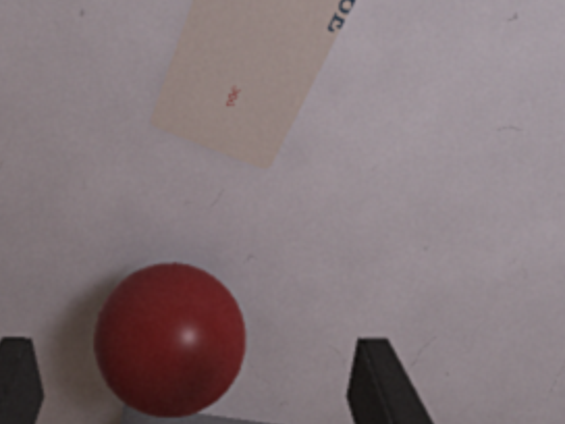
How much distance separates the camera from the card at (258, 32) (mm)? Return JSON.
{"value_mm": 200}
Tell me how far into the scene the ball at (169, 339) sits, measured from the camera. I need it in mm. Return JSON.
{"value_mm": 193}
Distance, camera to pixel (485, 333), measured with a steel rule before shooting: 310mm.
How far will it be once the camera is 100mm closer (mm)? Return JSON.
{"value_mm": 210}
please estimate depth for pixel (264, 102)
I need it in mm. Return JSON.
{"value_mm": 232}
